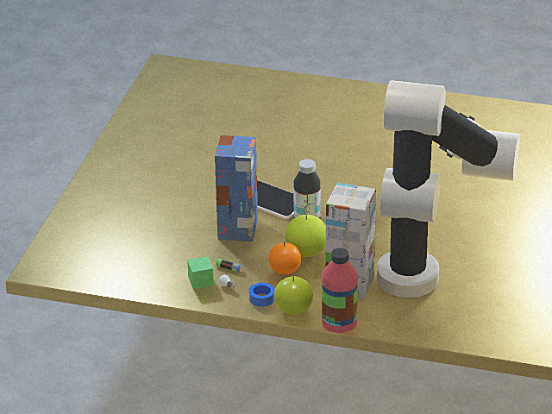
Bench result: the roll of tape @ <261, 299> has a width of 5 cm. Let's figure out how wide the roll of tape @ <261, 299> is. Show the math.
Real span = 5.0 cm, as given
There's nothing to calculate: the width is 5.0 cm.
